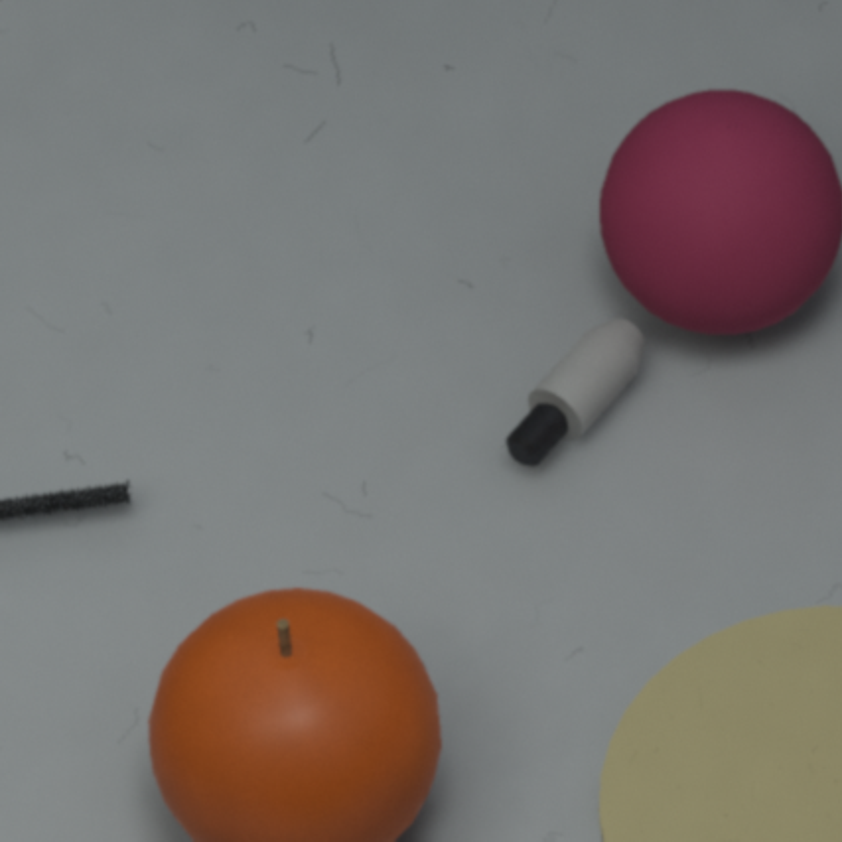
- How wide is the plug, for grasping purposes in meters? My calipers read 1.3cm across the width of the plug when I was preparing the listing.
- 0.013 m
